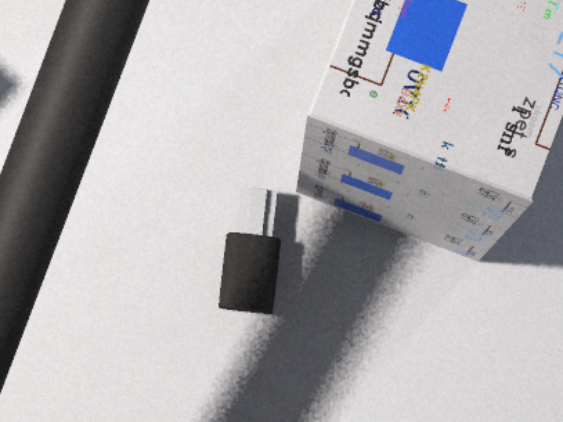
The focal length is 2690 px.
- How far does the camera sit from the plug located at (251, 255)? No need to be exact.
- about 86 cm
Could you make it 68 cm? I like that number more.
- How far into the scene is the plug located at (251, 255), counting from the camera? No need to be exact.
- about 86 cm
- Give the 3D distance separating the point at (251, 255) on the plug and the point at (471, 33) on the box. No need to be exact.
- about 17 cm
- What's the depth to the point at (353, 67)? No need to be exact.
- about 70 cm
